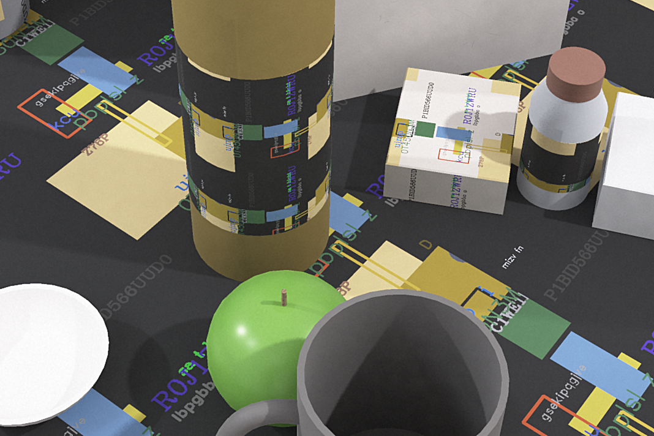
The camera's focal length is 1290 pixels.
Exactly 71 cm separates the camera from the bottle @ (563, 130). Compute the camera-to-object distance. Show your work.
Depth = 71.0 cm (as stated)
Answer: 71.0 cm
